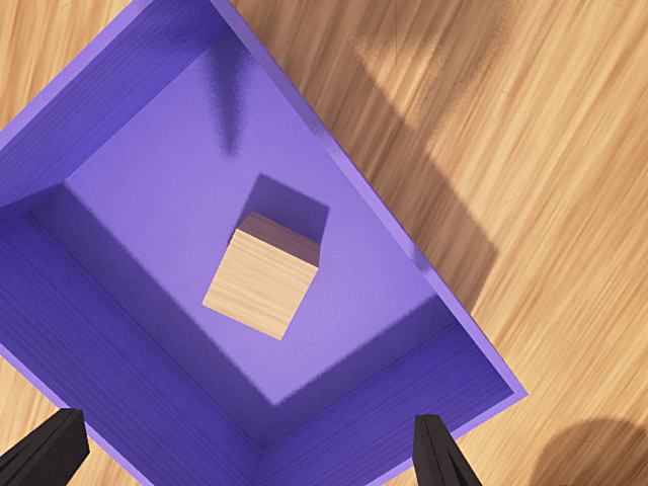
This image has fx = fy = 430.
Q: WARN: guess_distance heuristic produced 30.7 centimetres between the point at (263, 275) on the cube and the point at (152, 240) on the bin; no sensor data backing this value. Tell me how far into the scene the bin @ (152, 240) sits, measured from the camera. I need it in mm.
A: 226 mm
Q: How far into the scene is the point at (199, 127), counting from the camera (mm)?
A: 210 mm
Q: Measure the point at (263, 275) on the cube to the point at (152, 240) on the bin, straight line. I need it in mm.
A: 76 mm
